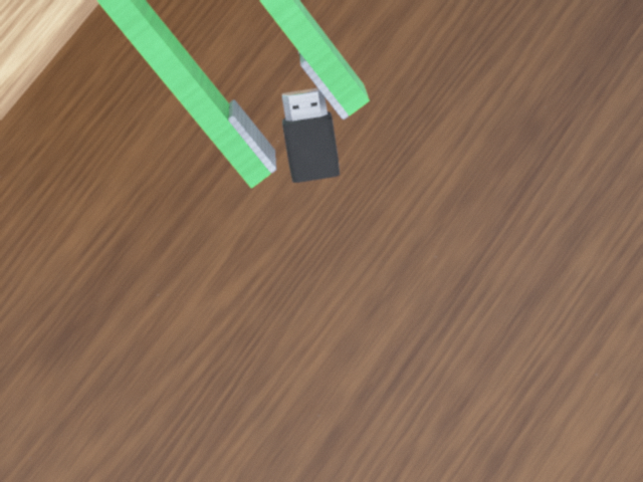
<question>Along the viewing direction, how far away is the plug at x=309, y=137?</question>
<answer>Around 429 mm.</answer>
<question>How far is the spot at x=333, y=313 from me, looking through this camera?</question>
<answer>Depth: 1394 mm.</answer>
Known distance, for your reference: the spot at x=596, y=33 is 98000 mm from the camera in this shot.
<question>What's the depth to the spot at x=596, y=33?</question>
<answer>It looks closer to 1478 mm, so I'd double-check that 98000 mm.</answer>
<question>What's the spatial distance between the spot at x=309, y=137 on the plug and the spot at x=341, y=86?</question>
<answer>It comes to 22 mm.</answer>
